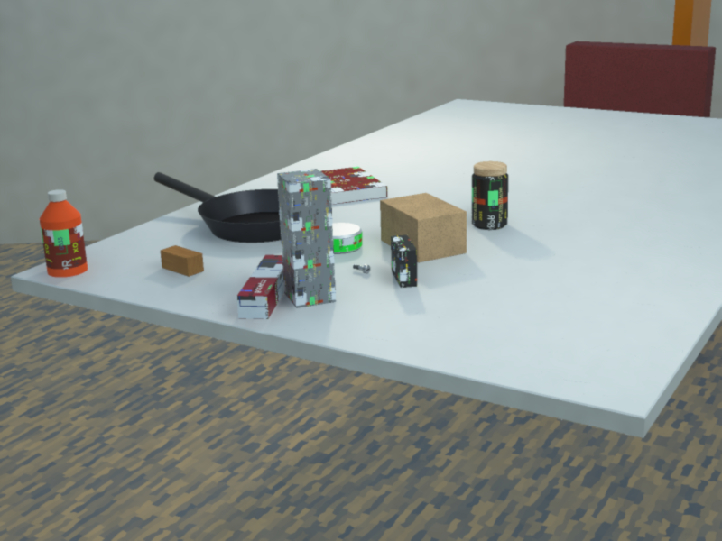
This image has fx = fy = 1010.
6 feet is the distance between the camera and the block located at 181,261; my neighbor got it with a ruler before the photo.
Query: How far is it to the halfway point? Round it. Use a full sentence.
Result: That comes to 3 feet.
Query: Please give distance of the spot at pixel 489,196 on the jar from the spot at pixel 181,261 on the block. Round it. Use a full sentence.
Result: Measured point to point, the spot at pixel 489,196 on the jar and the spot at pixel 181,261 on the block are 2 feet apart.
